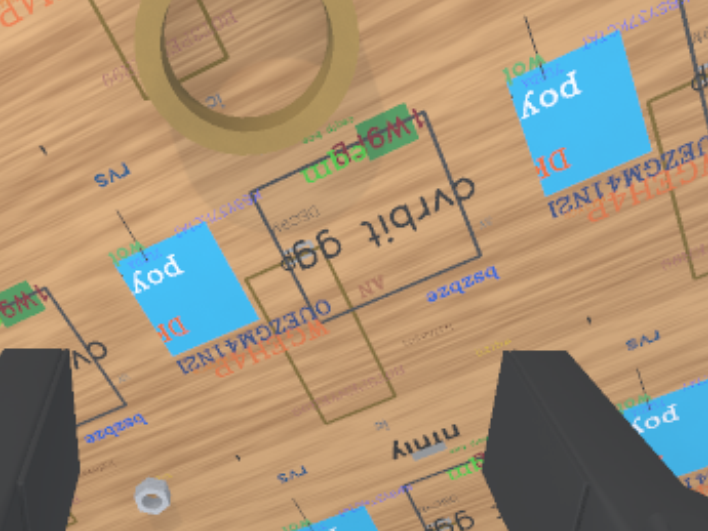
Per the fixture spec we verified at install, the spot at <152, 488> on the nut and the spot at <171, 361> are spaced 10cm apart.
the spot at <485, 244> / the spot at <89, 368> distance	26.3cm
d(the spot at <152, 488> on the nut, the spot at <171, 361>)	10cm
